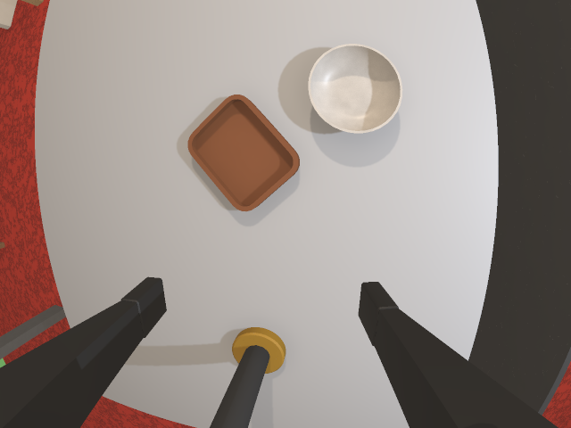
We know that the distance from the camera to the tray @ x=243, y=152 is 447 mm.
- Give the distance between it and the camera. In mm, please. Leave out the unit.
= 447
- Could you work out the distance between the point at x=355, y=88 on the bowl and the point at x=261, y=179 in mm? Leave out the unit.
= 206
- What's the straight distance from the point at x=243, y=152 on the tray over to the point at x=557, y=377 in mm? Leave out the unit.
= 723
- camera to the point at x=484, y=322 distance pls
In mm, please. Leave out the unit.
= 630
